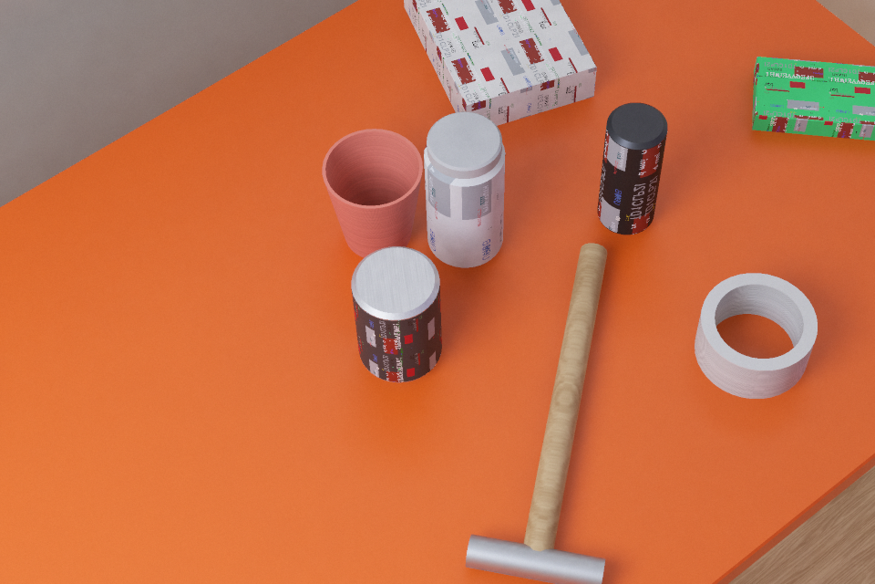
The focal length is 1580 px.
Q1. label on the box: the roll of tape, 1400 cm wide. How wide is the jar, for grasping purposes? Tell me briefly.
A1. Somewhere near 7 cm.

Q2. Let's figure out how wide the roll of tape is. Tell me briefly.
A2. That 1400 cm doesn't fit this picture. I'd estimate 10 cm.

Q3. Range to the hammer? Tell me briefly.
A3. Around 132 cm.

